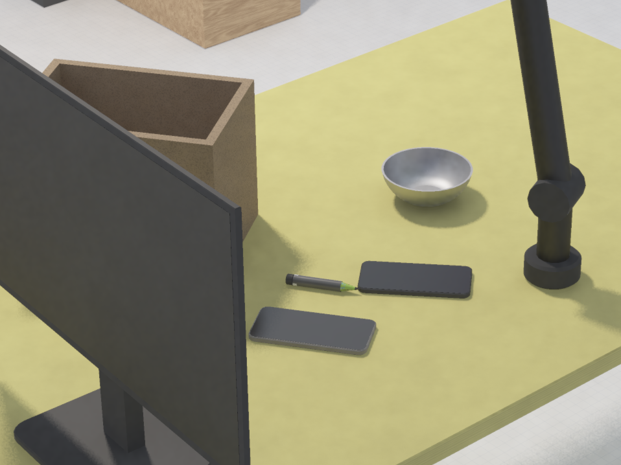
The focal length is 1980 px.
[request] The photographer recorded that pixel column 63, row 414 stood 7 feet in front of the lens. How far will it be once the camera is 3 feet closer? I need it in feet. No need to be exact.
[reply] 4 feet
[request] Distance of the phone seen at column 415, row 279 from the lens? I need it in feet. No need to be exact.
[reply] approx. 8 feet
